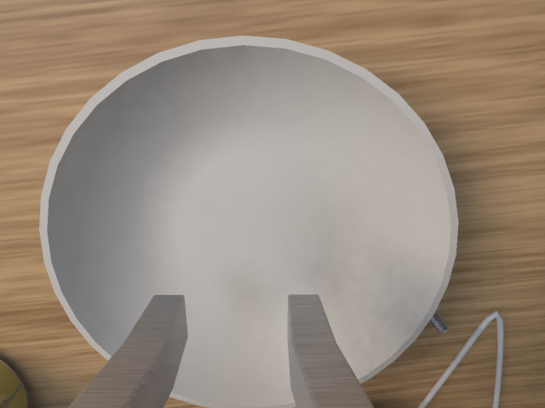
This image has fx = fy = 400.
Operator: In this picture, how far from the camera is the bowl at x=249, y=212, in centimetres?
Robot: 18.4
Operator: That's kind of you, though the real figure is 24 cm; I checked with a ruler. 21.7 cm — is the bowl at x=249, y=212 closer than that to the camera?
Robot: Nope.
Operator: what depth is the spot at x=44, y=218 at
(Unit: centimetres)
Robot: 20.2
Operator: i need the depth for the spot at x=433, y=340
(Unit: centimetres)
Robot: 28.3
